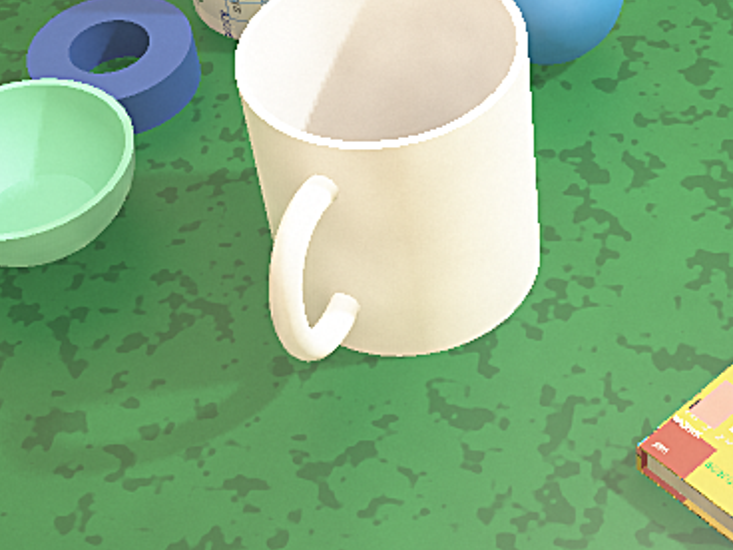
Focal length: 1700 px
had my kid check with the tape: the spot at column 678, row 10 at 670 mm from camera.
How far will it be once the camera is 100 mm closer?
570 mm
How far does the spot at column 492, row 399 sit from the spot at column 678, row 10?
Approximately 205 mm
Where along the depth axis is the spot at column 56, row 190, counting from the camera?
Approximately 635 mm
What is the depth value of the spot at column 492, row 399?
Approximately 550 mm
